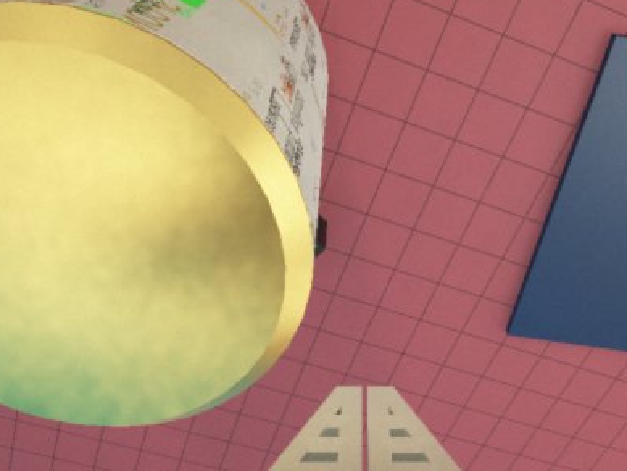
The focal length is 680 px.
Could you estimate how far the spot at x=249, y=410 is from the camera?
about 264mm
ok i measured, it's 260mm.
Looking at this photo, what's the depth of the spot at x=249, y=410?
260mm
